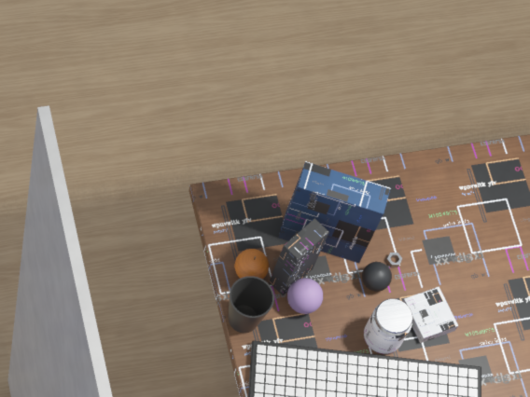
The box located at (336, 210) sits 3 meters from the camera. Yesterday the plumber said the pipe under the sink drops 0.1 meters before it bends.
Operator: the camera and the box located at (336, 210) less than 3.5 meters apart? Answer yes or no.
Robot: Yes.
